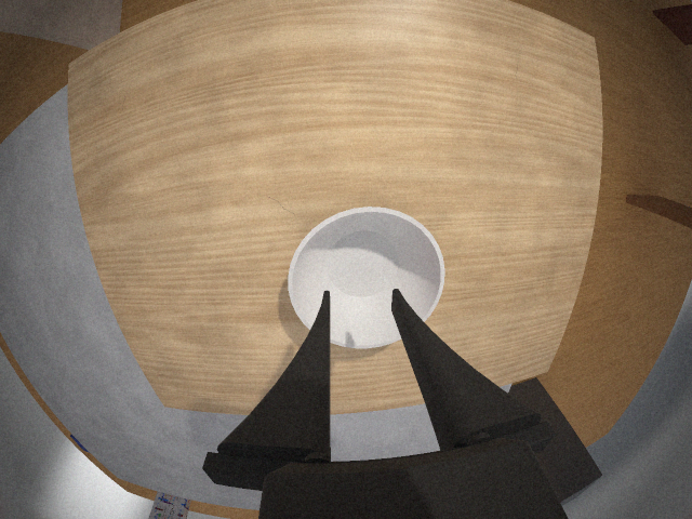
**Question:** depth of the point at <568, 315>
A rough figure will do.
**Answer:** The camera is separated from the point at <568, 315> by 26 cm.

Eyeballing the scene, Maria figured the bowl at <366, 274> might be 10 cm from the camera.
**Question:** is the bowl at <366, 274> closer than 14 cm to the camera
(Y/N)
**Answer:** N

